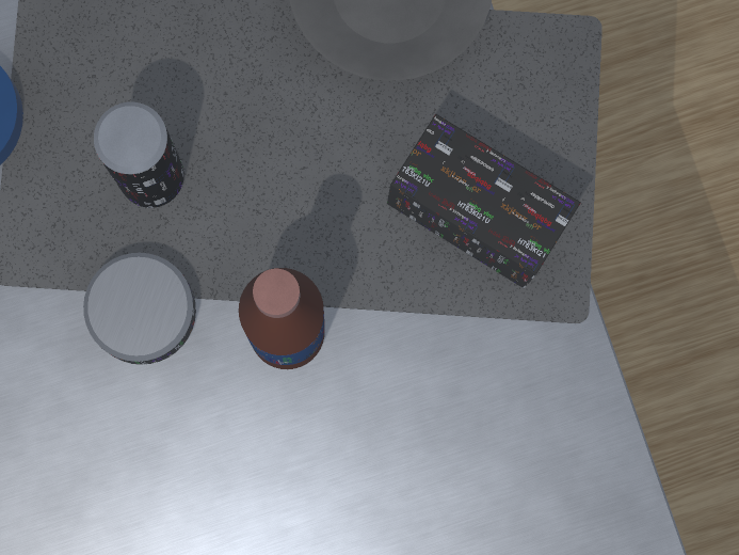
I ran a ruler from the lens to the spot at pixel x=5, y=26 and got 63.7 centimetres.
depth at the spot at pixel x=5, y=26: 63.7 centimetres
